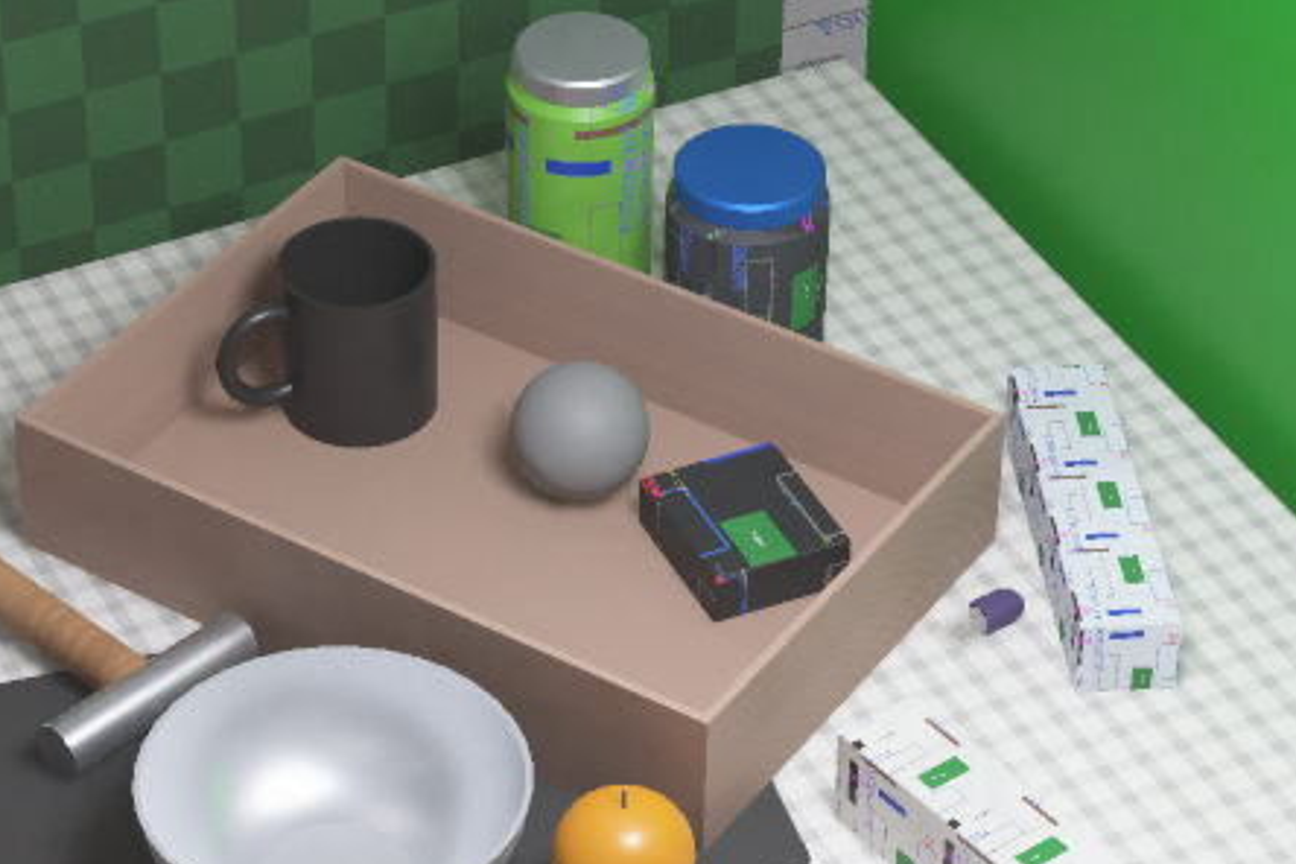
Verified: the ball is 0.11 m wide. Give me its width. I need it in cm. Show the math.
True size ~ 11.0 cm (as stated)
No estimate is needed, so the answer is 11.0 cm.
